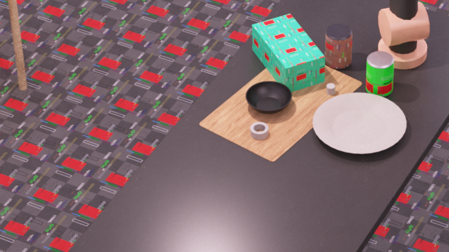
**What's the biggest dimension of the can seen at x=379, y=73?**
0.12 m

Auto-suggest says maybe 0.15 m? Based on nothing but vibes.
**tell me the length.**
0.12 m

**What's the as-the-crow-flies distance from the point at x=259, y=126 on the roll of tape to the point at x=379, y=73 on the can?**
0.36 m

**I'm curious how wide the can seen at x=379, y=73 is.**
0.07 m

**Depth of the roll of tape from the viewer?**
4.8 m

